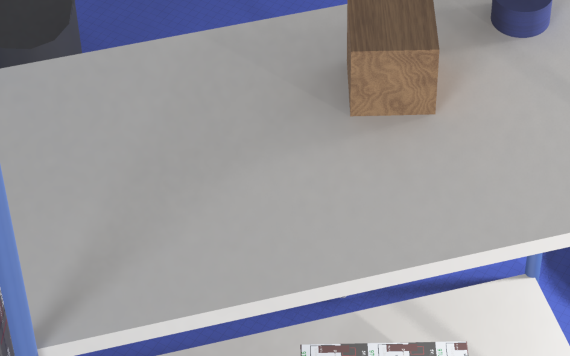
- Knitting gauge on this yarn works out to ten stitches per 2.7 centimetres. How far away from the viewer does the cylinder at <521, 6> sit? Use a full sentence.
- The range from the camera to the cylinder at <521, 6> is 105.8 centimetres.
